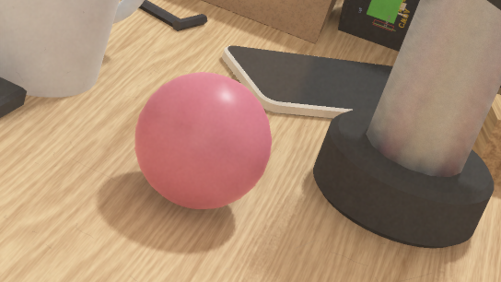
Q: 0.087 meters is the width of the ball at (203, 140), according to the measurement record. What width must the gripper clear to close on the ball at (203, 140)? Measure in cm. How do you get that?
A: Physical span = 8.7 cm, as given
There's nothing to calculate: the width is 8.7 cm.
